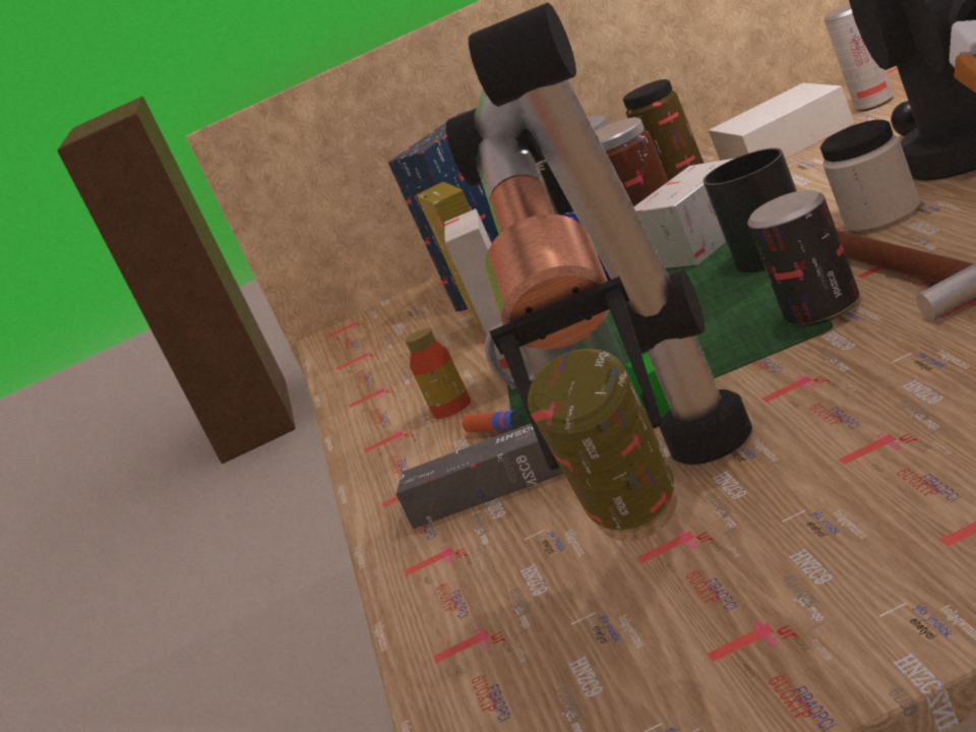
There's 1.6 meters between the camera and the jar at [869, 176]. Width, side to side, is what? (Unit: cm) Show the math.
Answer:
Depth = 160.0 cm (your figure)
Edge pixels: (831, 190), (906, 163)
Size in pixels = √((906 − 831)² + (190 − 163)²) = 80 px
Focal length ≈ 1570 px
Physical size = depth × size in pixels / focal length = 160.0 × 80 / 1570 = 8.2 cm
